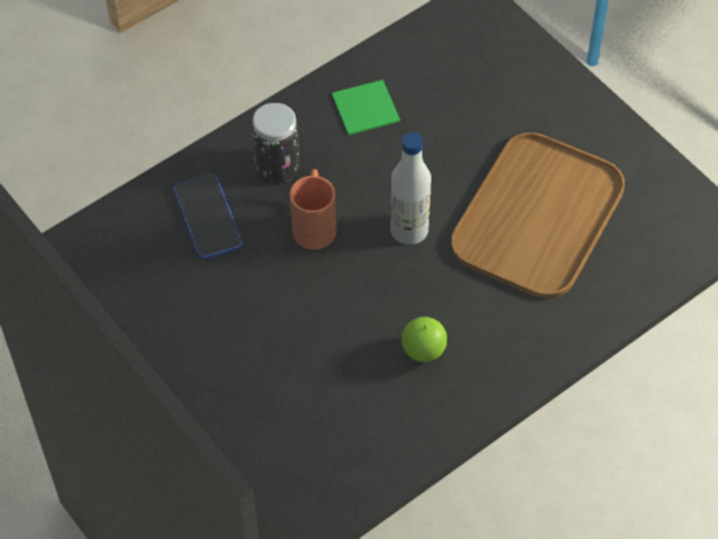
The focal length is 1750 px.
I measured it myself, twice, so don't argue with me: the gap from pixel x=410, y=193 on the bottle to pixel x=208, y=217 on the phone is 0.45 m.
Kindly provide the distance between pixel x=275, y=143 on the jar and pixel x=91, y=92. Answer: ~1.82 m.
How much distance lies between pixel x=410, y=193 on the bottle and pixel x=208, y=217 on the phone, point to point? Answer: 0.45 m.
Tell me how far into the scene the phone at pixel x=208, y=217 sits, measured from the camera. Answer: ~3.61 m.
